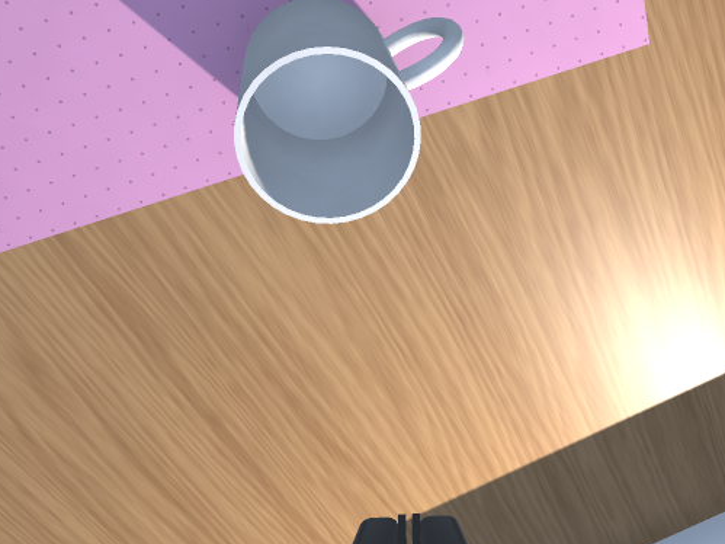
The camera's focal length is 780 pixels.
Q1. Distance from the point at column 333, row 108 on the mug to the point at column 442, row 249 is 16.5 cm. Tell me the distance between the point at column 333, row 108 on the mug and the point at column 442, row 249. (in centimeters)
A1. The direct distance between the point at column 333, row 108 on the mug and the point at column 442, row 249 works out to 16.5 cm.

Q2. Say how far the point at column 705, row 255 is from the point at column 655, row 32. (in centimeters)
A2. The straight-line distance between the point at column 705, row 255 and the point at column 655, row 32 is 23.1 cm.

